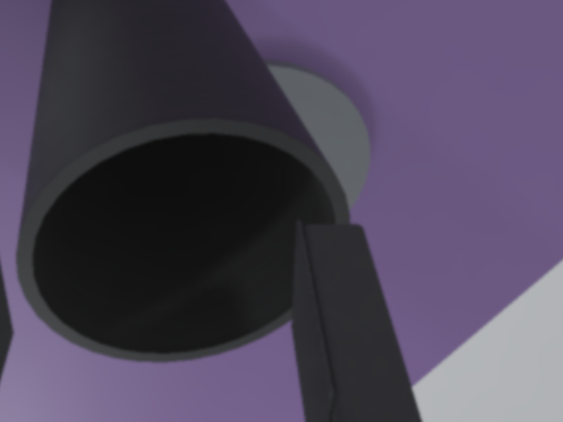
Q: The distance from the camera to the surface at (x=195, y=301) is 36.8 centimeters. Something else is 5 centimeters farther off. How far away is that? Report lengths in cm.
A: 41.8 centimeters
